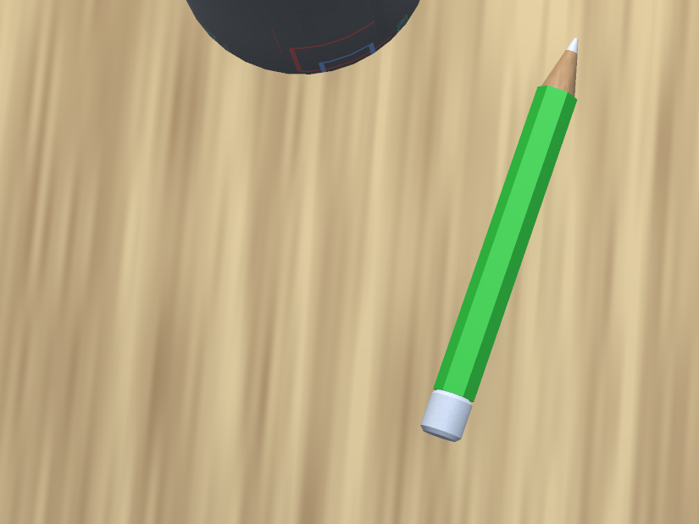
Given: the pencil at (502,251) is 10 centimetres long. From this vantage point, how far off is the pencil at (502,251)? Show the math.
True size ~ 10.0 cm (from the question)
Edge pixels: (438, 437), (576, 38)
Size in the image = sqrt((576 - 438)**2 + (437 - 38)**2) = 422 px
Focal length ~ 2450 px
Depth = focal length * true size / size in the image = 2450 * 10.0 / 422 = 58.1 cm
